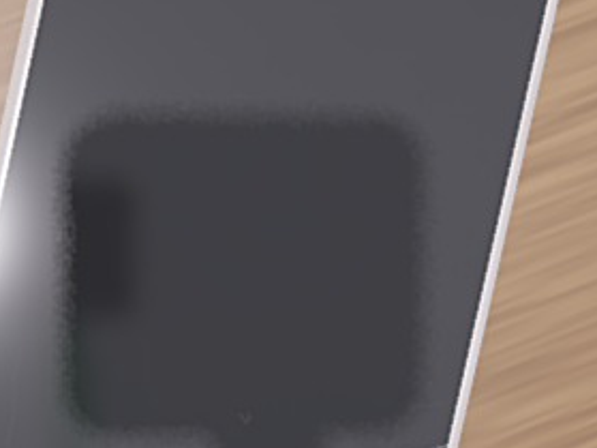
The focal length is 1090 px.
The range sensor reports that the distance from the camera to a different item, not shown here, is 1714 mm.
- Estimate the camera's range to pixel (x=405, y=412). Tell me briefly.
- About 151 mm from the camera.
